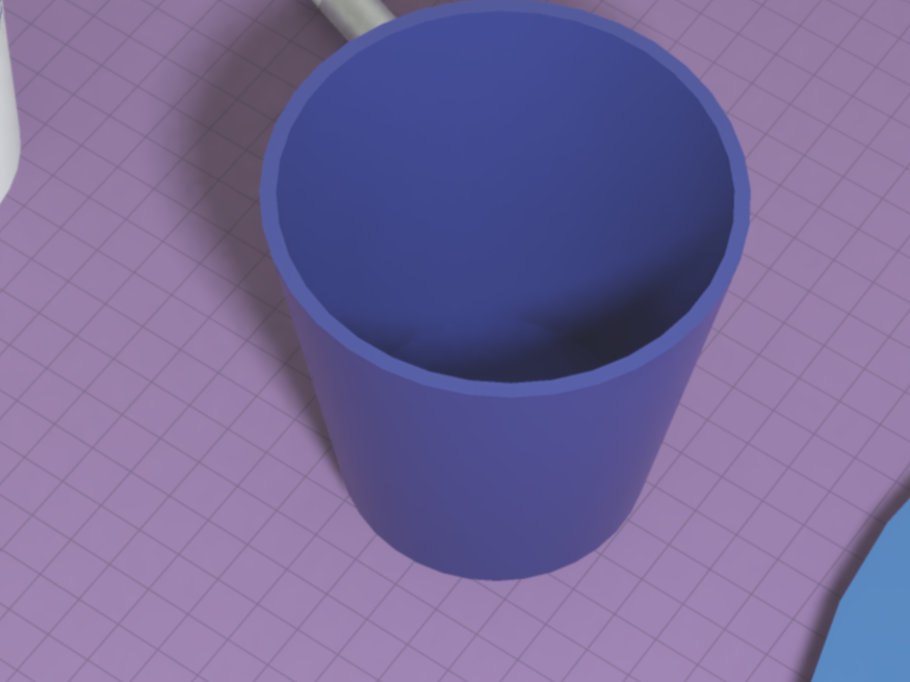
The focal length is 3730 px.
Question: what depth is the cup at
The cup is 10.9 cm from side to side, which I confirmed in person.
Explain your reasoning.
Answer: Actual span = 10.9 cm (given)
Opposite edges: (302, 349), (750, 206)
Span in the image = √((750 - 302)² + (349 - 206)²) = 470 px
Depth = focal length · actual span / span in the image = 3730 · 10.9 / 470 = 86.5 cm
